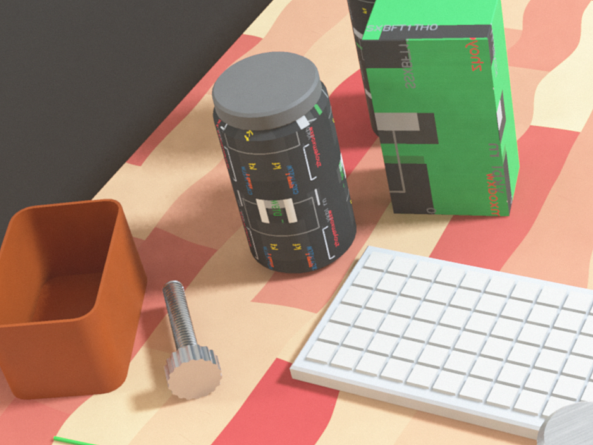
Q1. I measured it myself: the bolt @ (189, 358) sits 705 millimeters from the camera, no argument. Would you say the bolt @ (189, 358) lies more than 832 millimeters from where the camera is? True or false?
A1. false

